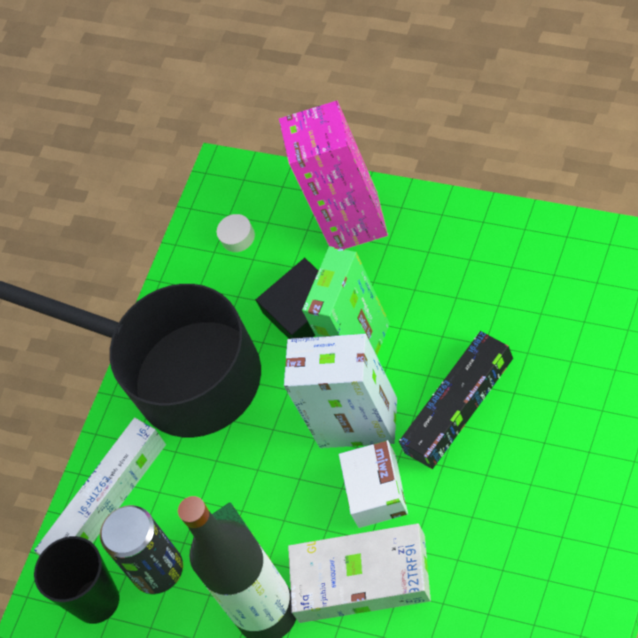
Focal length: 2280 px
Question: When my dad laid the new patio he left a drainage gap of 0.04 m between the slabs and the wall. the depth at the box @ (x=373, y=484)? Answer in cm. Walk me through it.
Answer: Actual span ~ 6.6 cm
Edges: (346, 489), (400, 478)
Span in the image = sqrt((400 - 346)**2 + (489 - 478)**2) = 55 px
Depth = focal length * actual span / span in the image = 2280 * 6.6 / 55 = 273.6 cm
